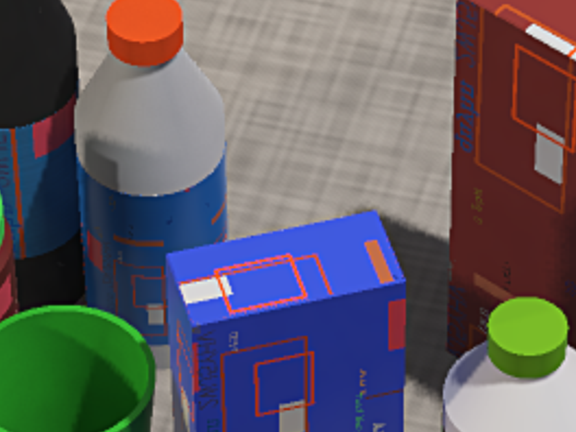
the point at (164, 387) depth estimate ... 161cm
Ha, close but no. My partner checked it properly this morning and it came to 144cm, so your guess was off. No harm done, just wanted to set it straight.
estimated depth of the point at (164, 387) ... 144cm
